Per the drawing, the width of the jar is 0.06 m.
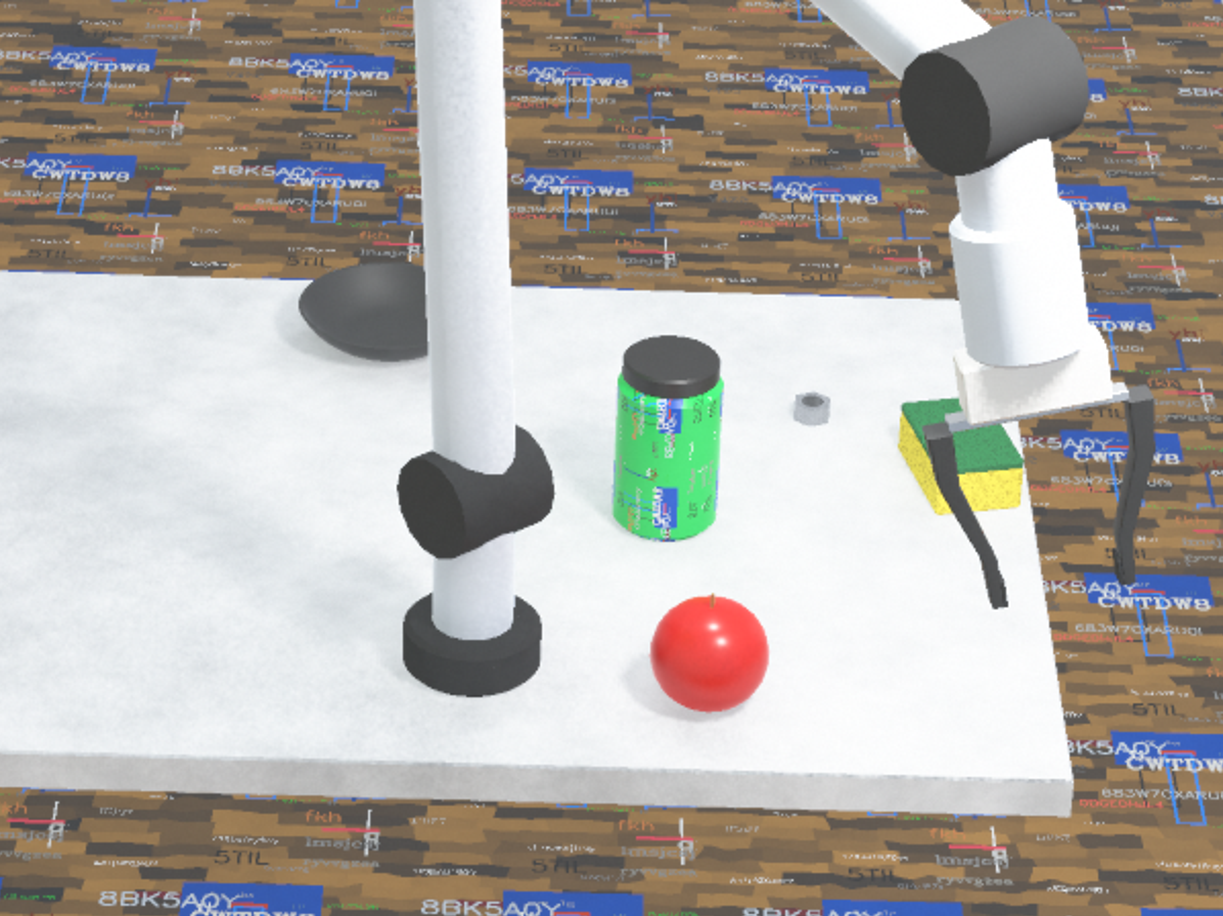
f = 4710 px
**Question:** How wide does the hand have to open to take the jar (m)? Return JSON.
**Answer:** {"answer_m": 0.06}

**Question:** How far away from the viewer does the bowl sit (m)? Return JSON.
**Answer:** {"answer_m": 2.95}

